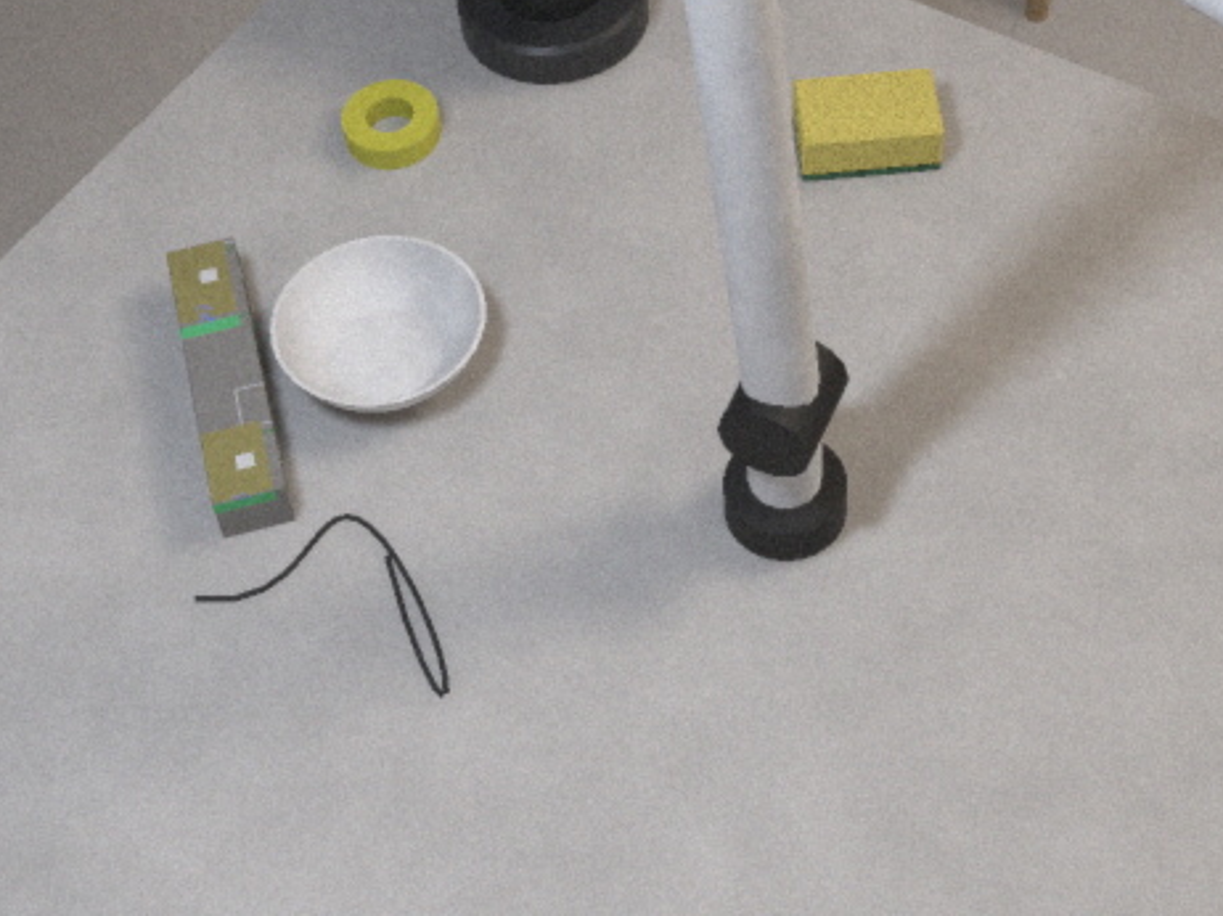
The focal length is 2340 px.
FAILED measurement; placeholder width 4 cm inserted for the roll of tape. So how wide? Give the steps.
Depth ≈ 152.3 cm
Endpoints: (342, 124), (438, 124)
Span in the image = 438 - 342 = 96 px
Real span = depth · span in the image / focal length = 152.3 · 96 / 2340 = 6.2 cm
